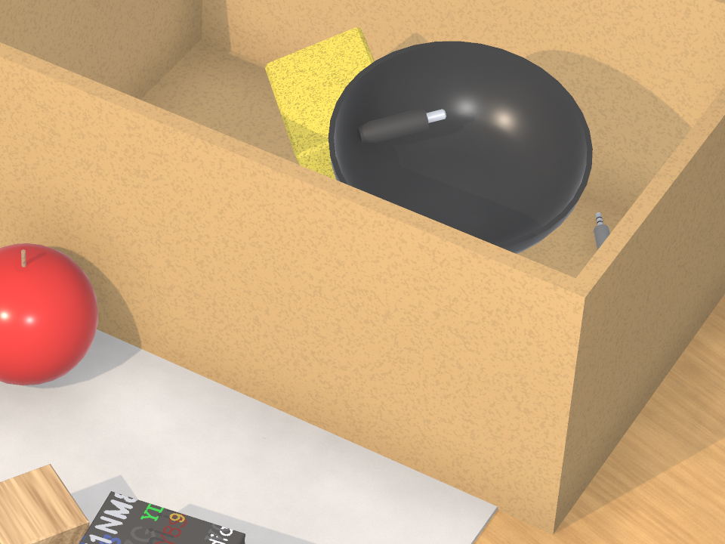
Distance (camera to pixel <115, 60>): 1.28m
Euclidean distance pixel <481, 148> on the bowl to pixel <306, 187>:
0.12m
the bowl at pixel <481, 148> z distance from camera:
1.19m
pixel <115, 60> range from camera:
1.28m
